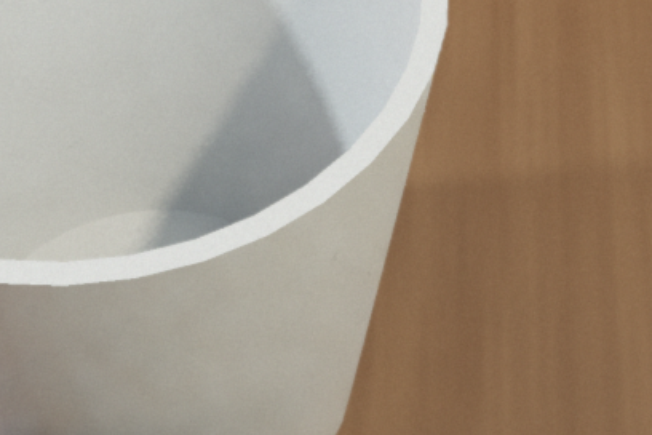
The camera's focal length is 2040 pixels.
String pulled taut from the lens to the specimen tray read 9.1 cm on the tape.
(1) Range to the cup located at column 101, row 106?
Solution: 29.9 cm or so.
